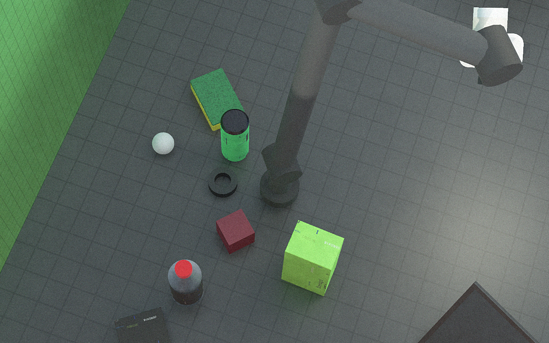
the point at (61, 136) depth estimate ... 2.58 m
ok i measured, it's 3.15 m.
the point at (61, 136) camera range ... 3.15 m
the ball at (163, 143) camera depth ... 2.34 m
